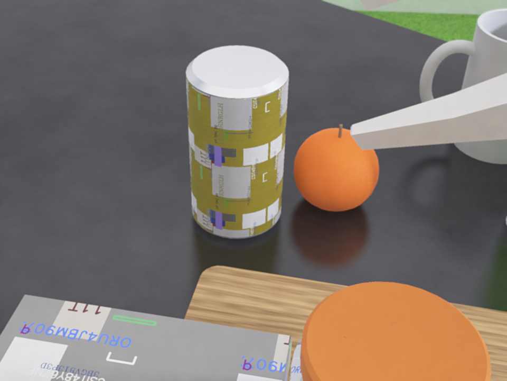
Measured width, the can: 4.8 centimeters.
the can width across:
4.8 centimeters.
